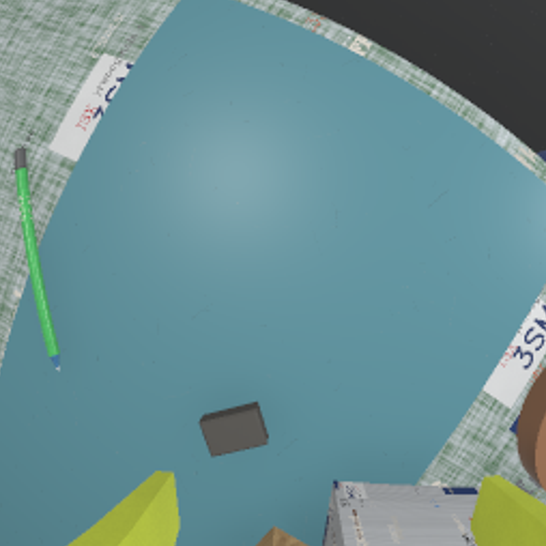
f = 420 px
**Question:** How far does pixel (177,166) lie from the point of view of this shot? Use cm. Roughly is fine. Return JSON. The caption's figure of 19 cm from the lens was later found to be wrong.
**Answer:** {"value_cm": 21}

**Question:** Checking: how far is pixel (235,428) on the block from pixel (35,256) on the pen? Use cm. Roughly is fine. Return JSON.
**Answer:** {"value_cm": 15}

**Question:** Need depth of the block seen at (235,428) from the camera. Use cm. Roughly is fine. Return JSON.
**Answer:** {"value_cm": 20}

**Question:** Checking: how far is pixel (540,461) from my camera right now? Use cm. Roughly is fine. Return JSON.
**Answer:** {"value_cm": 18}

